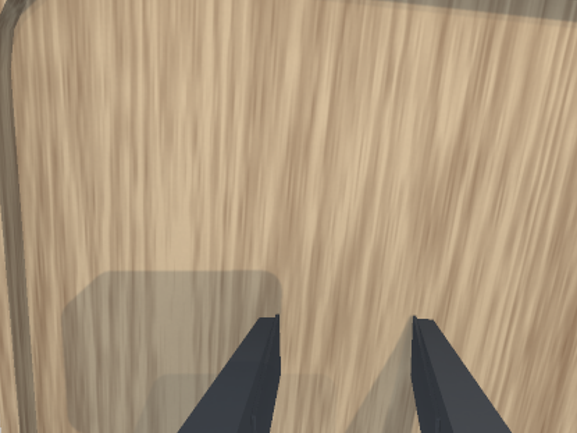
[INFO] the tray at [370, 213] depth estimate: 12.3 cm
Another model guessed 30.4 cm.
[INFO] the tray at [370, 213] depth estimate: 12.3 cm
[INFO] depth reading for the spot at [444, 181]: 11.9 cm
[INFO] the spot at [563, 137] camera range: 11.3 cm
